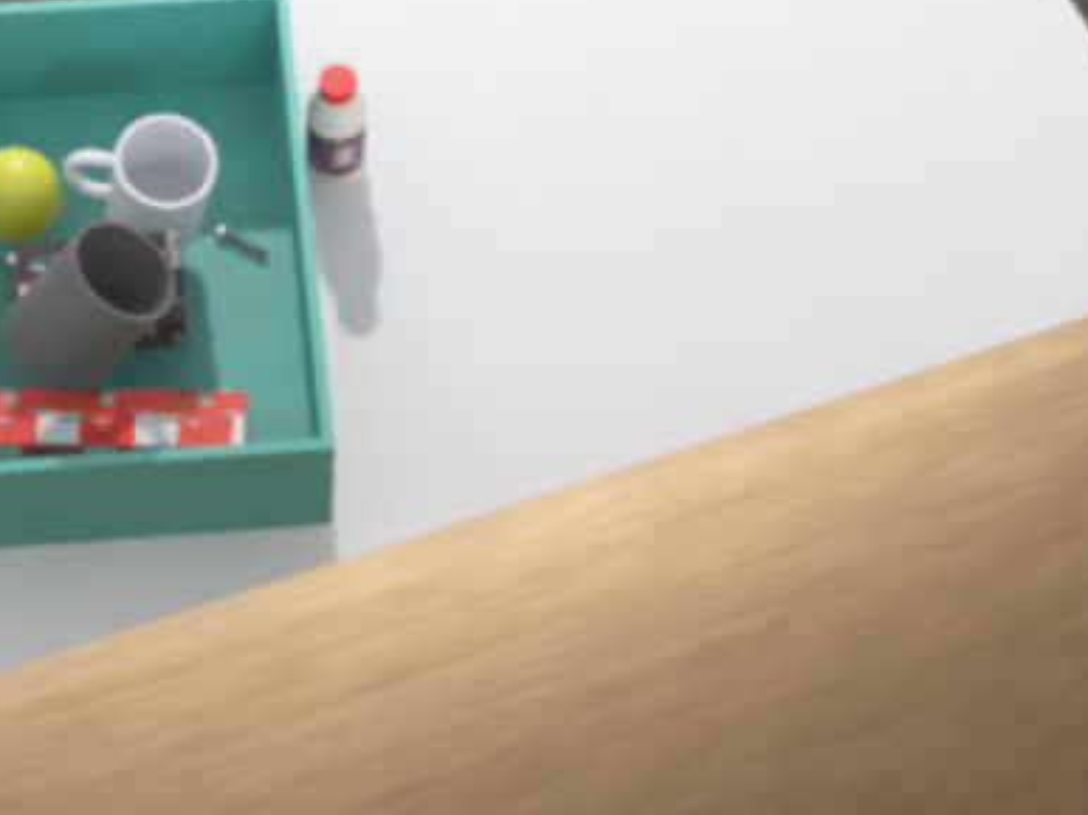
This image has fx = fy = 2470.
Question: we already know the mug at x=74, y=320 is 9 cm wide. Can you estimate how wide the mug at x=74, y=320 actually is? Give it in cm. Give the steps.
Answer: Actual size = 9.0 cm (from the question)
There's nothing to calculate: the width is 9.0 cm.
